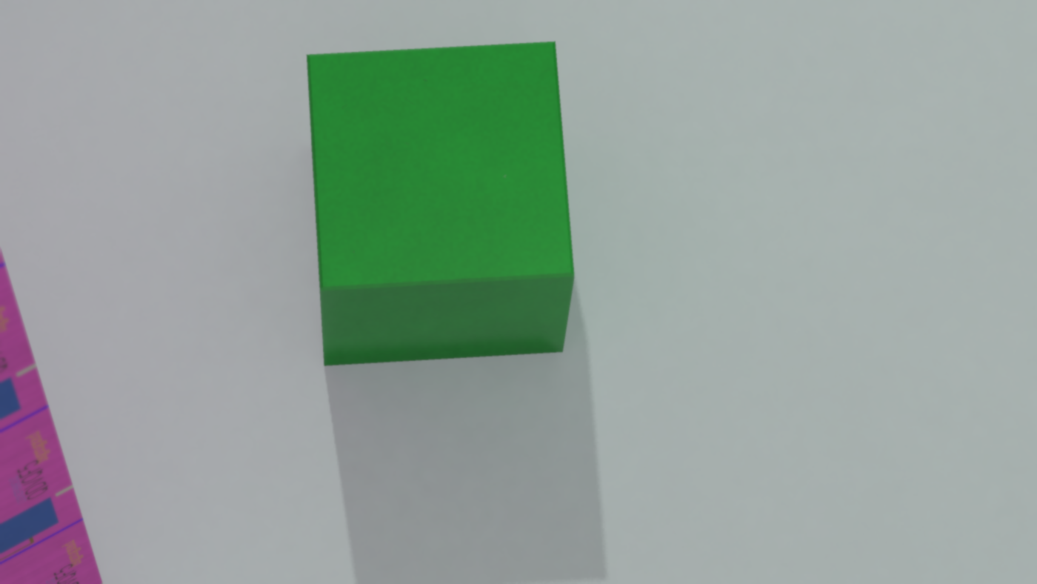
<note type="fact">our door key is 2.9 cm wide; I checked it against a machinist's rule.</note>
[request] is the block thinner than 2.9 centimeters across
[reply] nope
